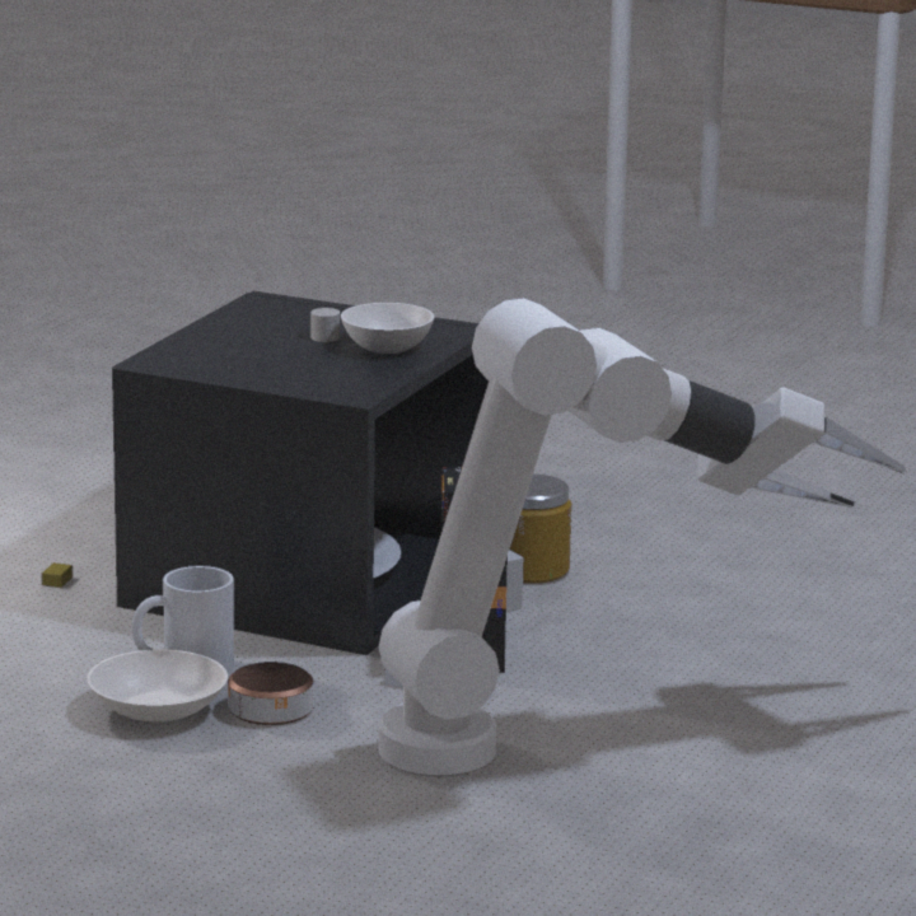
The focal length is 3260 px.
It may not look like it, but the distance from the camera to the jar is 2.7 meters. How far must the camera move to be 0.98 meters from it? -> 1.72 meters
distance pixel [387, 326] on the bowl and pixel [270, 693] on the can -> 0.38 meters
